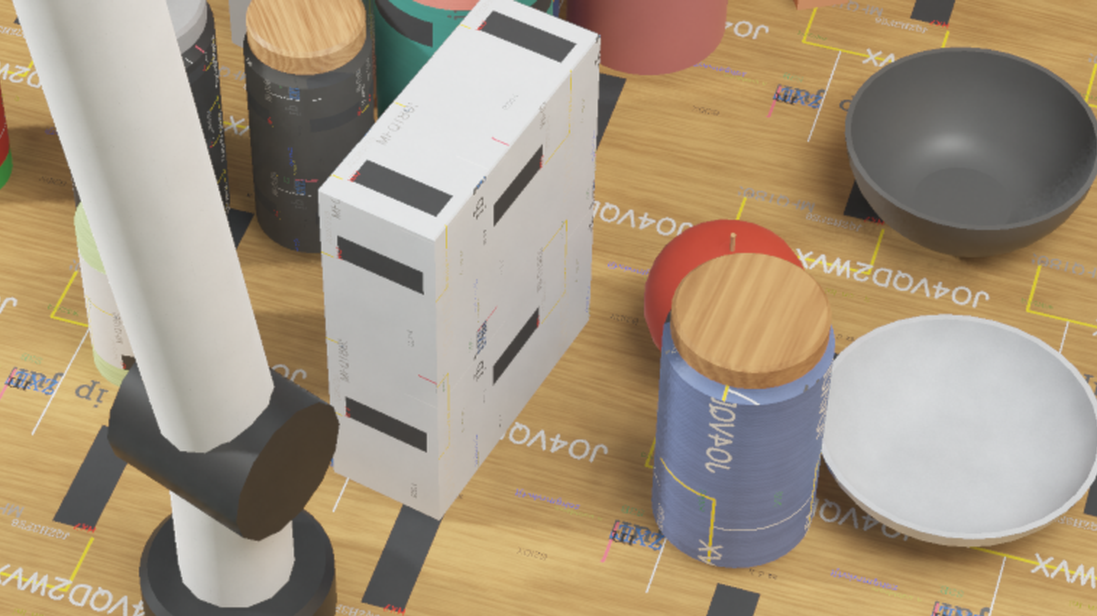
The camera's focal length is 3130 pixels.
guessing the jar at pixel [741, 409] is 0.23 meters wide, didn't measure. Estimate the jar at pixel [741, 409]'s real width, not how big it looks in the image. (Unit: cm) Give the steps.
Distance ≈ 139.8 cm
Endpoints: (658, 402), (826, 418)
Size in pixels = sqrt((826 - 658)^2 + (418 - 402)^2) = 169 px
Real size = distance * size in pixels / focal length = 139.8 * 169 / 3130 = 7.5 cm
